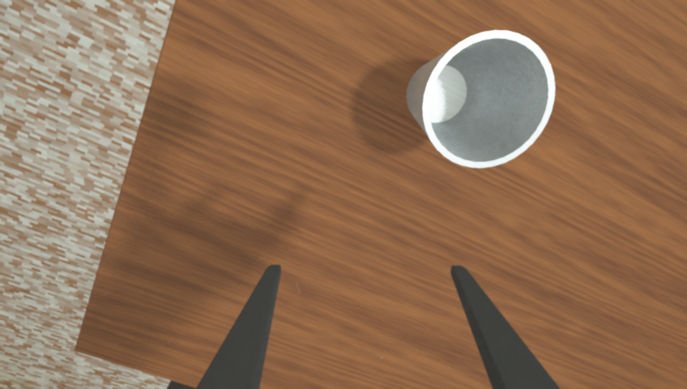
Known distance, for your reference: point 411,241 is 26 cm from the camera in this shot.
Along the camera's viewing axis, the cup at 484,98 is 20 cm out.
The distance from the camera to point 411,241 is 26 cm.
